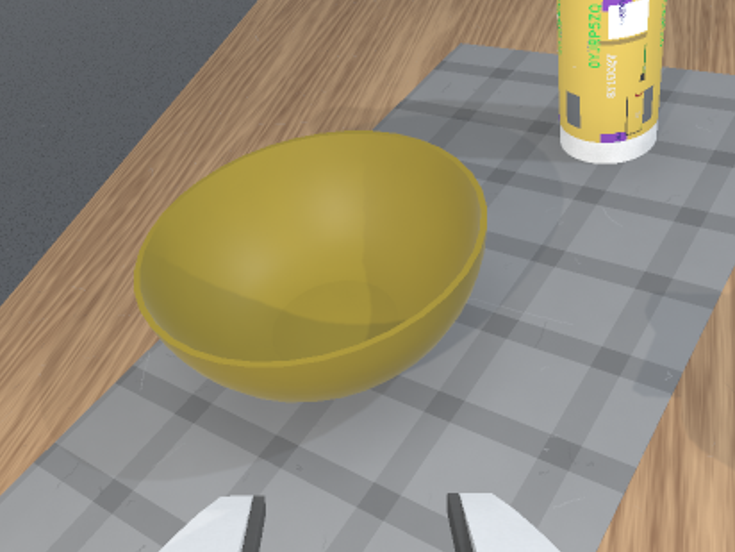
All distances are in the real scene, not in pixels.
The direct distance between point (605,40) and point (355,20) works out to 320 mm.
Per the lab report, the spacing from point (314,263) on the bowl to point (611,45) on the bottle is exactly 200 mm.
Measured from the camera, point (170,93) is 2696 mm away.
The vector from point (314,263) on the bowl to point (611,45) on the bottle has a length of 200 mm.
